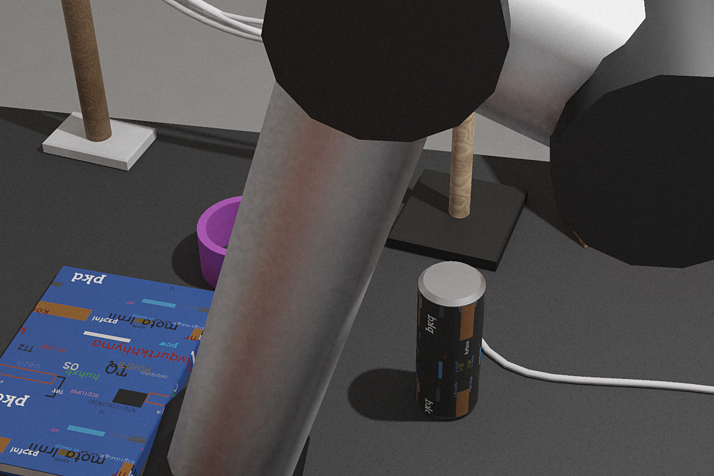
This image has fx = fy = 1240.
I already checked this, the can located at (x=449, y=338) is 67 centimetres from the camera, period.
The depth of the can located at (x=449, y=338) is 67 centimetres.
